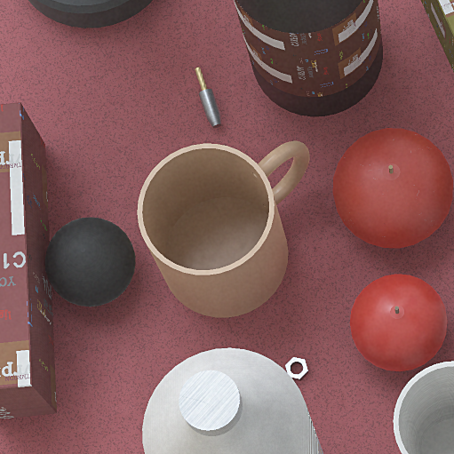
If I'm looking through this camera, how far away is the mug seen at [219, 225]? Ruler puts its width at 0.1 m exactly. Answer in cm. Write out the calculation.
Physical span = 10.0 cm, as given
Endpoints: (140, 229), (282, 229)
Apparent span = 282 - 140 = 142 px
Focal length ≈ 2240 px
Distance from the camera = focal length · physical span / apparent span = 2240 · 10.0 / 142 = 157.7 cm
